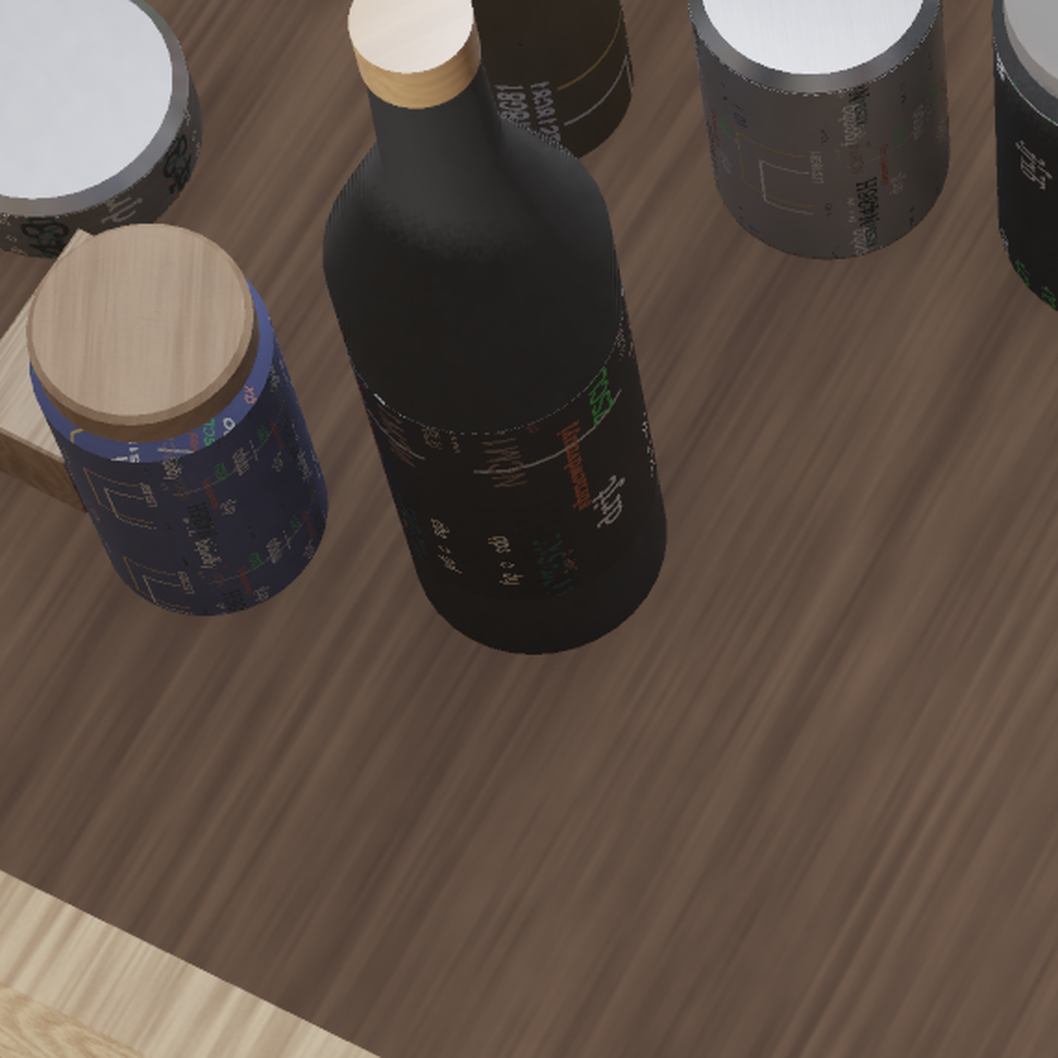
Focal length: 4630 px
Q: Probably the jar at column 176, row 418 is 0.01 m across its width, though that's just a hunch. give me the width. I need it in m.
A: 0.07 m.
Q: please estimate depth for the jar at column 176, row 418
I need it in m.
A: 1.26 m.
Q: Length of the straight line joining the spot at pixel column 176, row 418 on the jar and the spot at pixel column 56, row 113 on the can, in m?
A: 0.19 m.
